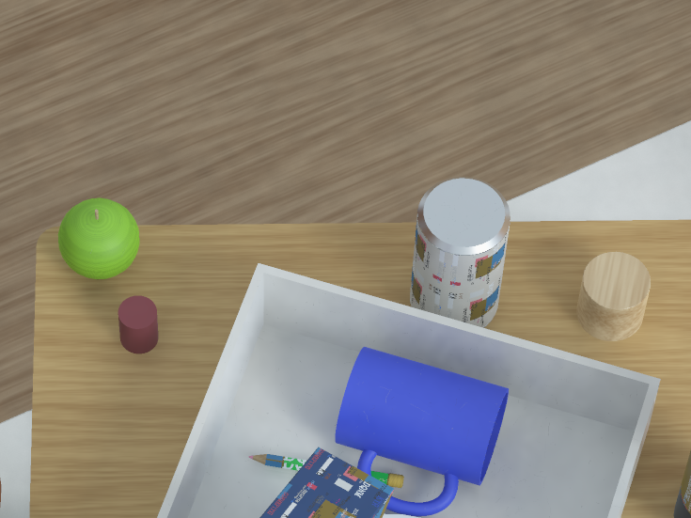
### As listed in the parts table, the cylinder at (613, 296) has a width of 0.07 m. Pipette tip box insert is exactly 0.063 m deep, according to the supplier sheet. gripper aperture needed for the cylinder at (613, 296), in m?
0.07

